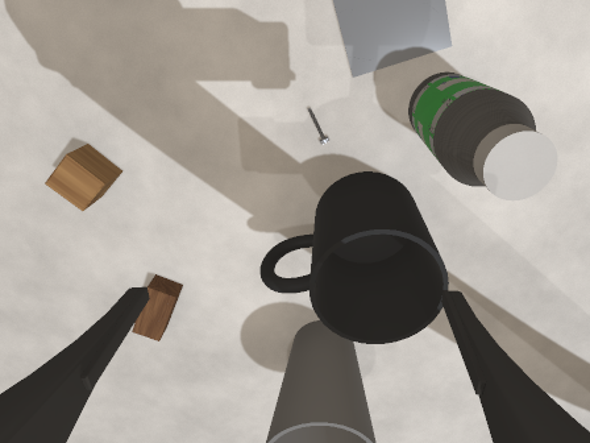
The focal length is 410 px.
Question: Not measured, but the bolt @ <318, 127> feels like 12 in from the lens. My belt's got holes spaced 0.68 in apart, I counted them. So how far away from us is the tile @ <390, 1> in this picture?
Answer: Approximately 9.9 in.

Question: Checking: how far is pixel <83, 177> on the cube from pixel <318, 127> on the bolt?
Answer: Around 6.5 in, point to point.

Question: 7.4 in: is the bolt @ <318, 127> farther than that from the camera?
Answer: Yes

